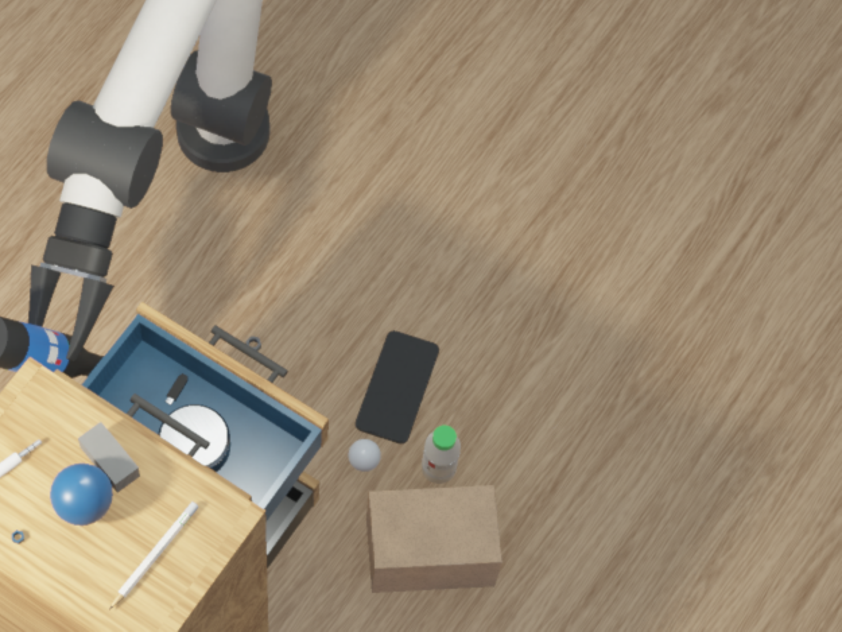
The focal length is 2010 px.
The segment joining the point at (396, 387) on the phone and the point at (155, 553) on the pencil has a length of 0.66 m.
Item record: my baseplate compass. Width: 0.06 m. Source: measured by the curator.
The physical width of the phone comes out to 0.07 m.
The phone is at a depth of 2.71 m.
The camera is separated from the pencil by 2.14 m.
